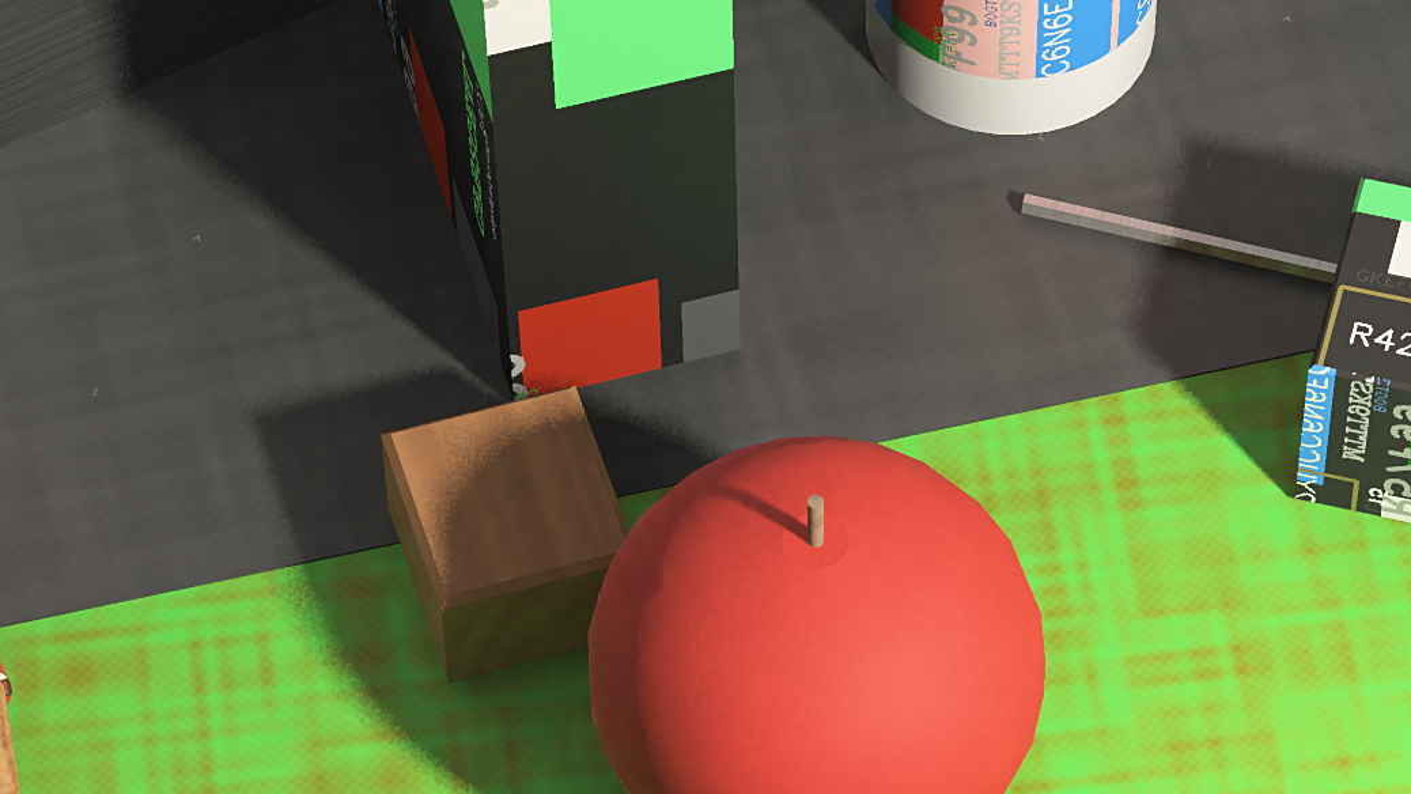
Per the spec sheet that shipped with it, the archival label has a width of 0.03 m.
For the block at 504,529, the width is 0.036 m.
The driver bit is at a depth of 1.008 m.
